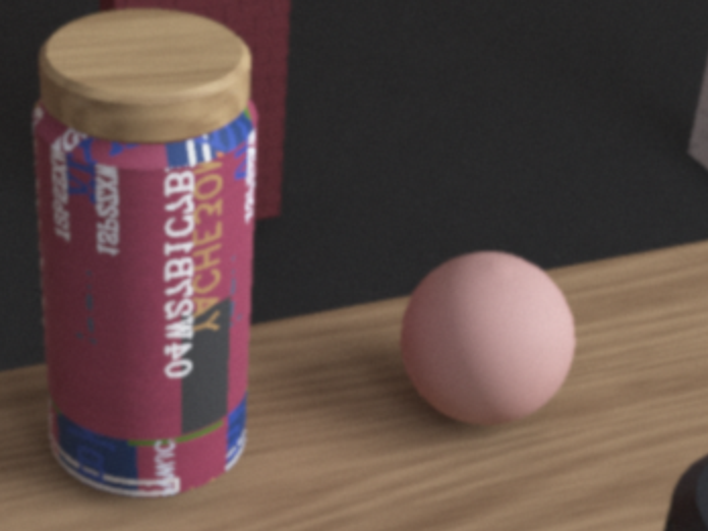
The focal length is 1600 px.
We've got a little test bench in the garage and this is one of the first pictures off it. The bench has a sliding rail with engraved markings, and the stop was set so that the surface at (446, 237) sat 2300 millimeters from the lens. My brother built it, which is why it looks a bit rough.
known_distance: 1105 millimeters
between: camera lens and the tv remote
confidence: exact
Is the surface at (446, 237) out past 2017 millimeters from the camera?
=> yes
